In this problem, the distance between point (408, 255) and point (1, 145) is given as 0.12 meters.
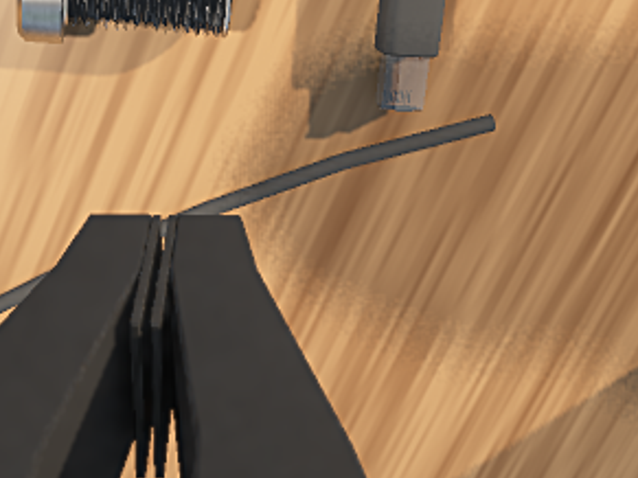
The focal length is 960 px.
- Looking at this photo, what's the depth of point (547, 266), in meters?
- The depth is 0.29 meters.
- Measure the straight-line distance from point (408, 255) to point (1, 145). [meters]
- Straight line: 0.12 meters.
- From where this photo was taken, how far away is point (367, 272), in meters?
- The camera is 0.28 meters from point (367, 272).
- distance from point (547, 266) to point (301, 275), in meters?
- I get 0.07 meters.
